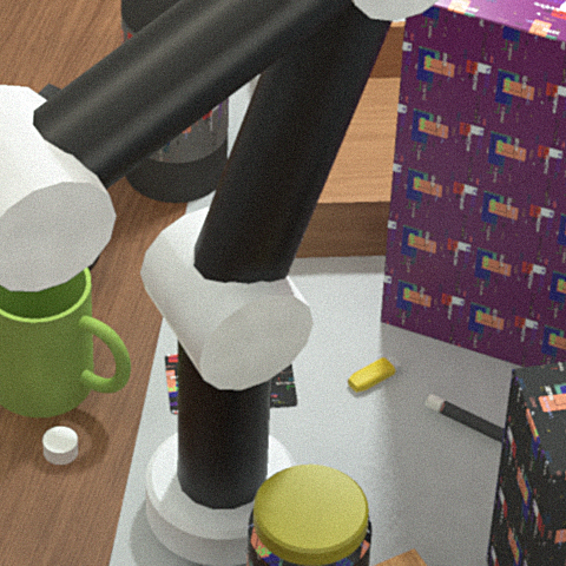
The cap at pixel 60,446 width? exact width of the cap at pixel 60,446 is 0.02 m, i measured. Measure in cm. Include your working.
Actual size = 2.0 cm (as stated)
There's nothing to calculate: the width is 2.0 cm.
